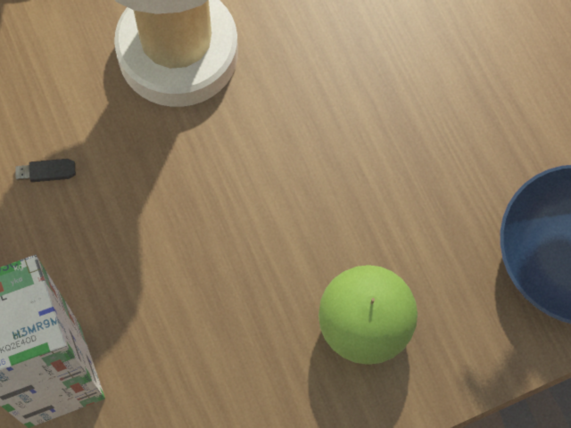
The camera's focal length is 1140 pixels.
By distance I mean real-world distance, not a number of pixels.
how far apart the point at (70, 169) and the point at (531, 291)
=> 0.411 meters.
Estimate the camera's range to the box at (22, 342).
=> 0.753 meters.
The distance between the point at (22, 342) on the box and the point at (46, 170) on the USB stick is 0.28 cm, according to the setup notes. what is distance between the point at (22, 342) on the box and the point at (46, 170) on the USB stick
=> 0.28 cm can't be right. It looks like about 0.275 meters.
